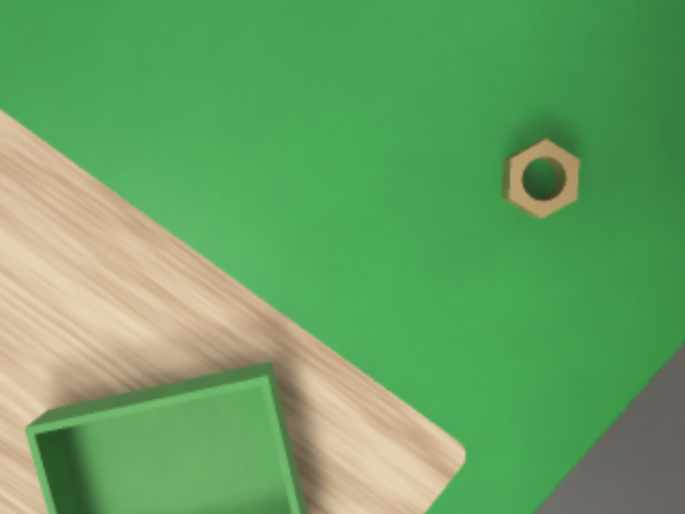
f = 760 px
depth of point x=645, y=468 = 124.3 cm
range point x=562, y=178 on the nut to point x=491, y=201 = 3.5 cm
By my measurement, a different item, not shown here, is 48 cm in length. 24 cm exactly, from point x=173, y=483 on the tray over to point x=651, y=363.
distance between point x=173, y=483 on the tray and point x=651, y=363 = 24 cm
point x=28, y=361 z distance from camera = 36.5 cm
